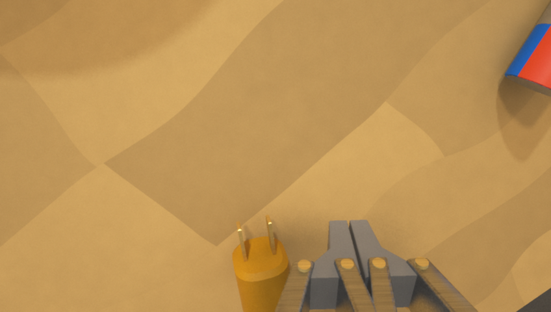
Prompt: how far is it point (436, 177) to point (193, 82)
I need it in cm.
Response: 12.5

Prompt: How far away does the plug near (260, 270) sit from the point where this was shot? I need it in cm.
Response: 14.9

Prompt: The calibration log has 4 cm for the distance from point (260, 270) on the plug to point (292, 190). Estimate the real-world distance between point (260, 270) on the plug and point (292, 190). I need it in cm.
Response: 4

